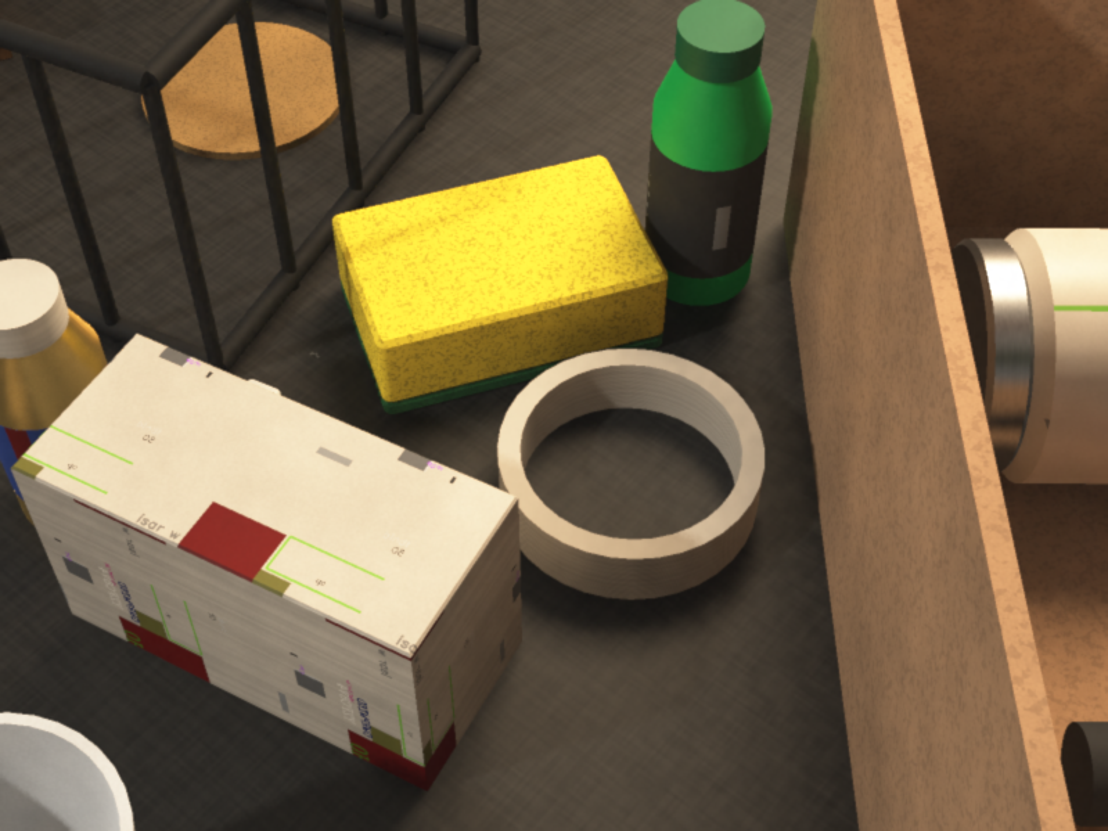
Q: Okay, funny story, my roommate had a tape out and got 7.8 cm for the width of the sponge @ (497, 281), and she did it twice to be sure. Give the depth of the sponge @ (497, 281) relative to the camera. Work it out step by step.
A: Actual span ≈ 7.8 cm (your figure)
Endpoints: (480, 183), (528, 378)
Span in pixels = √((528 − 480)² + (378 − 183)²) = 201 px
Focal length ≈ 1610 px
Depth = focal length × actual span ÷ span in pixels = 1610 × 7.8 ÷ 201 = 62.5 cm
